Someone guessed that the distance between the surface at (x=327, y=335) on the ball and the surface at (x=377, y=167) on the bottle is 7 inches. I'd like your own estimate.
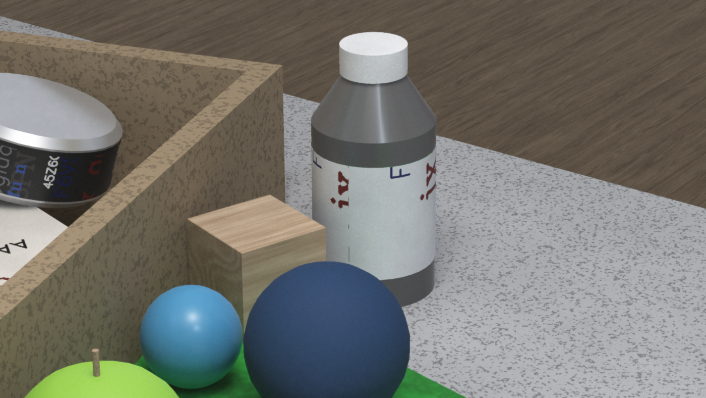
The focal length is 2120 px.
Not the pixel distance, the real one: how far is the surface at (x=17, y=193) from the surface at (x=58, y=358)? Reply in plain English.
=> Around 6.2 inches, point to point.
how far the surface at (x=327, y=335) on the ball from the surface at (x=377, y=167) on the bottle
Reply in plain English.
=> They're about 5.1 inches apart.
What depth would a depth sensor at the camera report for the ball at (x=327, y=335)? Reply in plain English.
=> Somewhere near 32 inches.
